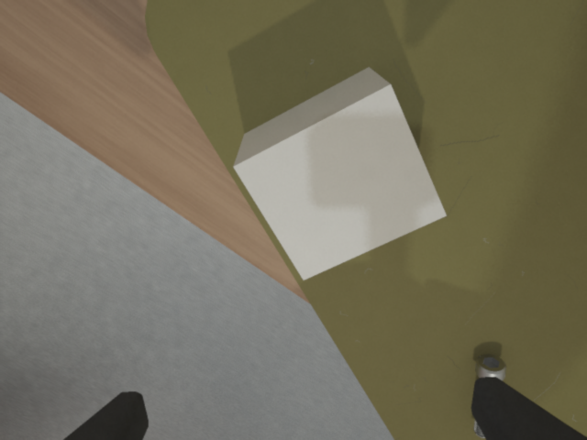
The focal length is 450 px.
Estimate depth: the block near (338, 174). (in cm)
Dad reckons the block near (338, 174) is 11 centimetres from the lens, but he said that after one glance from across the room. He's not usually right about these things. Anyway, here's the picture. about 13 centimetres
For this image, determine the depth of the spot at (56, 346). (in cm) about 113.7 centimetres
